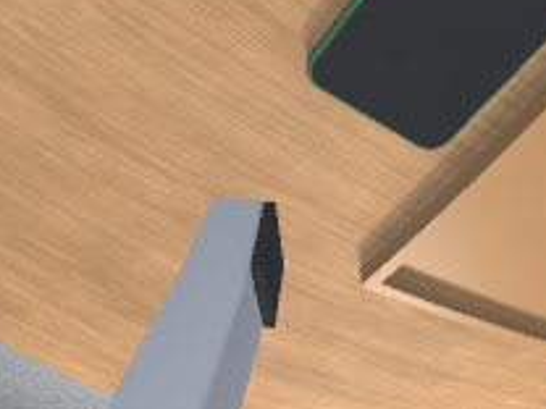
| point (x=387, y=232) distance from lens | 0.264 m |
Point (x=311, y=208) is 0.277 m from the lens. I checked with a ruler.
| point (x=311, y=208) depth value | 0.277 m |
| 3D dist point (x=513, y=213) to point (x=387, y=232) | 0.068 m |
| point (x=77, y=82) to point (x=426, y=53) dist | 0.162 m |
